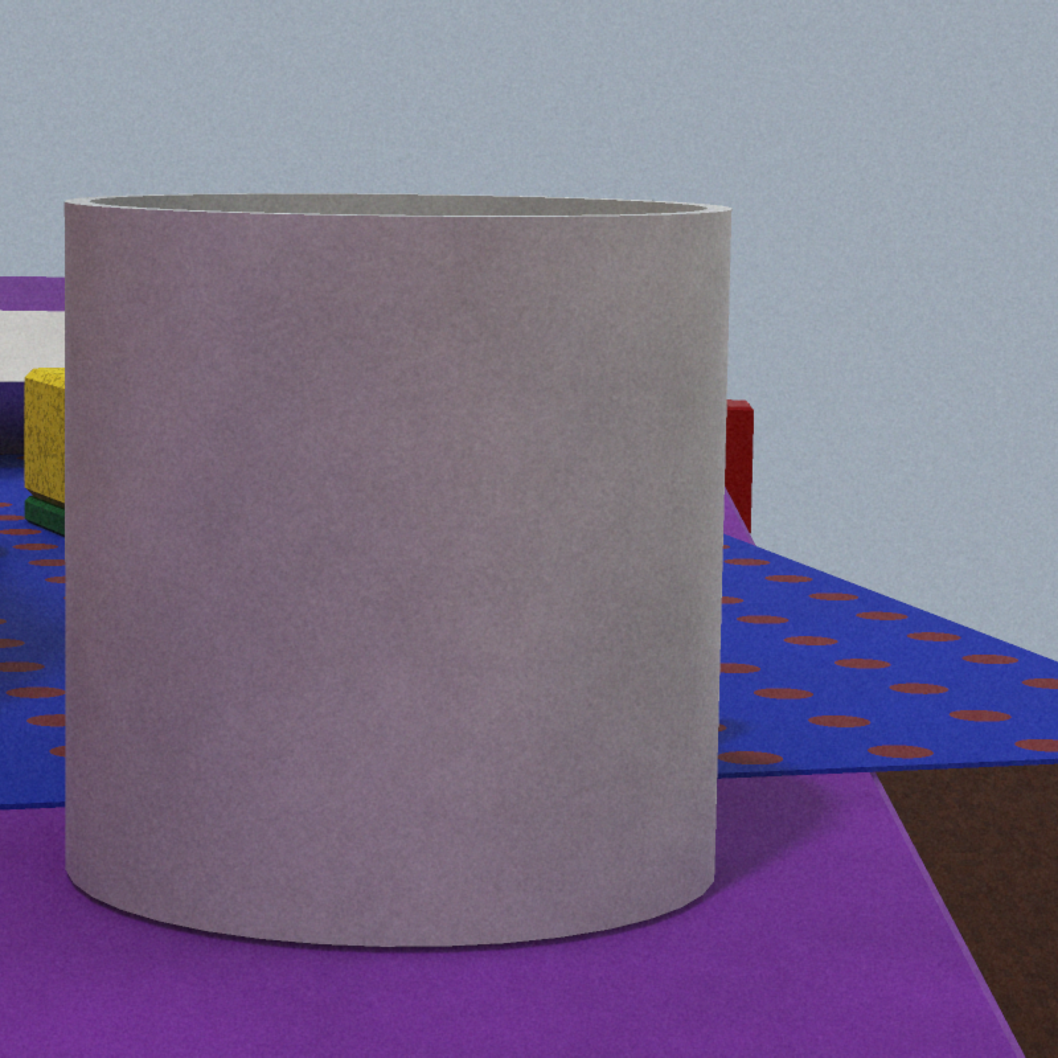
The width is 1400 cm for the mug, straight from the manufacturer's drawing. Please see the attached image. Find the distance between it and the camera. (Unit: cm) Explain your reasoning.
1400 cm can't be right, so I'll go by the picture.
Real size: about 7.9 cm
Edge pixels: (65, 569), (721, 569)
Size in the image = 721 - 65 = 656 px
Focal length: about 3220 px
Depth = focal length * real size / size in the image = 3220 * 7.9 / 656 = 38.8 cm
